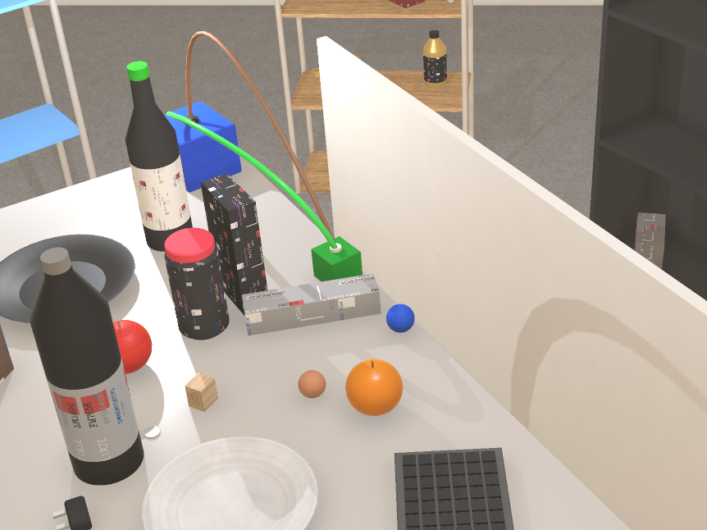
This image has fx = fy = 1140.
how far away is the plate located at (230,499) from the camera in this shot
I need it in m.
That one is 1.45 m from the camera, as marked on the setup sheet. 1.45 m
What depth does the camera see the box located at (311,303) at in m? about 1.71 m
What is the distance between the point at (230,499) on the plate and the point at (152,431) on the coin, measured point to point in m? about 0.18 m
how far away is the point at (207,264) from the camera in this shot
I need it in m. about 1.65 m
